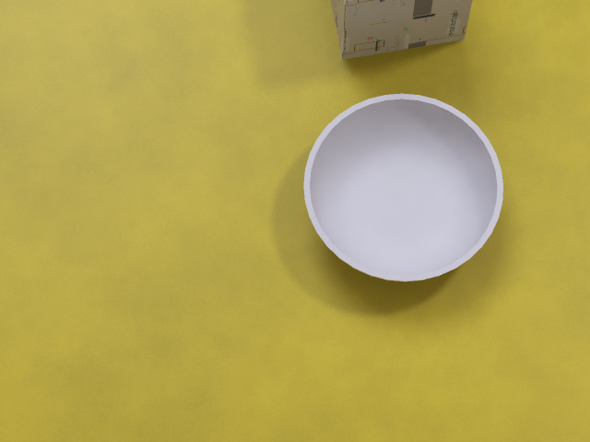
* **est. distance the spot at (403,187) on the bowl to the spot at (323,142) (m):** 0.05
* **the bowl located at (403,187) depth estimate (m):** 0.896
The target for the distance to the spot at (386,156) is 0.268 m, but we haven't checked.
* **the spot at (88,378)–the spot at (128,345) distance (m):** 0.026
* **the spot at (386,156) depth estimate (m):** 0.901
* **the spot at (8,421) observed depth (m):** 0.861
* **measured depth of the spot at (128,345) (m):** 0.873
